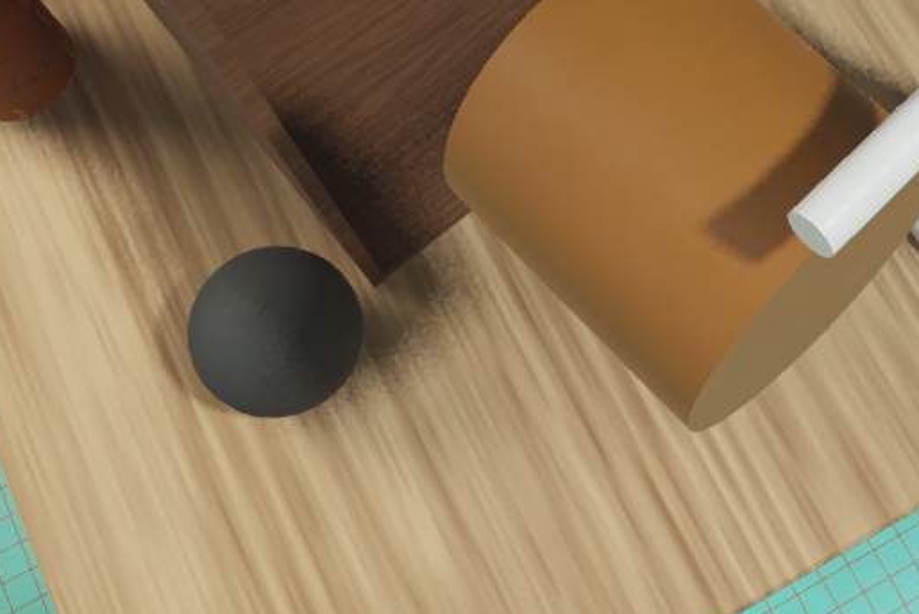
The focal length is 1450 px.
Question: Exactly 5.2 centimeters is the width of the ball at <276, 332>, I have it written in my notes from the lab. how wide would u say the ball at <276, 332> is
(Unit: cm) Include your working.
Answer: Real size = 5.2 cm (given)
Answer: 5.2 cm
